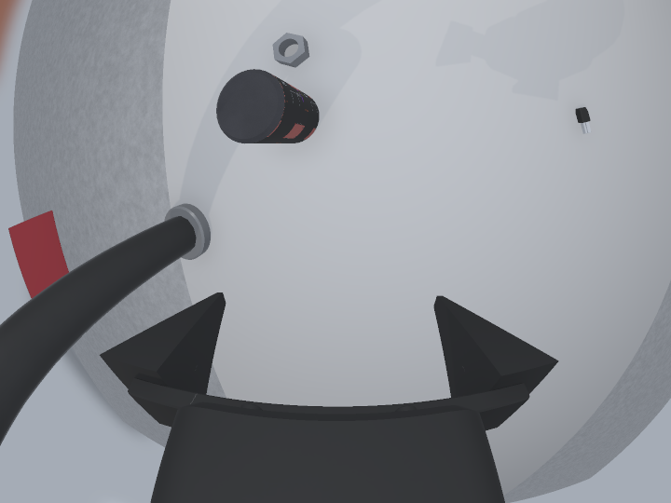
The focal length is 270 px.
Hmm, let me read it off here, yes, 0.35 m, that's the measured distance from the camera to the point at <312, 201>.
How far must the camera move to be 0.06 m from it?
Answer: 0.29 m.
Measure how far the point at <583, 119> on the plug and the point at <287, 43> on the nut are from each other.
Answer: 0.407 m.
